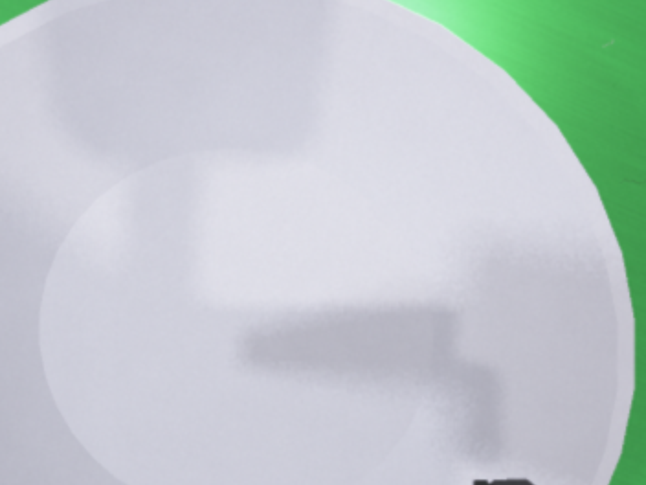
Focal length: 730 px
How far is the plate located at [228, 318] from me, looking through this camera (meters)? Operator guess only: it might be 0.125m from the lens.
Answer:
0.156
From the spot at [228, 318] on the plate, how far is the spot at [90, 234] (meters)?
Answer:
0.034
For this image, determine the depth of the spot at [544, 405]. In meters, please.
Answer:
0.149
